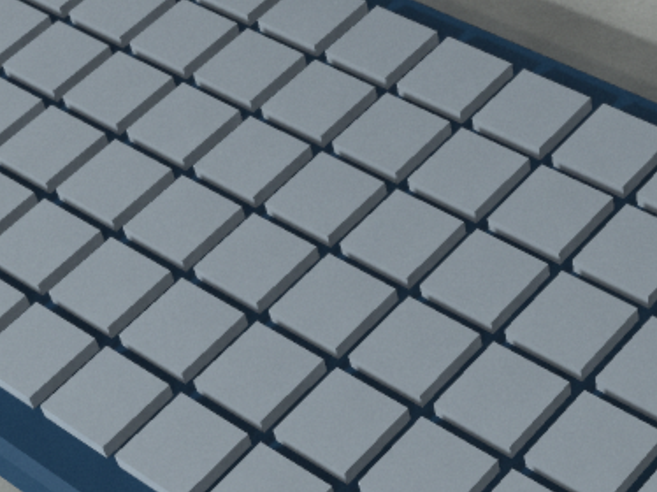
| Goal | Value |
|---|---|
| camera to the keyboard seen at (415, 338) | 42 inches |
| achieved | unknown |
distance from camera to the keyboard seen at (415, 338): 12 inches
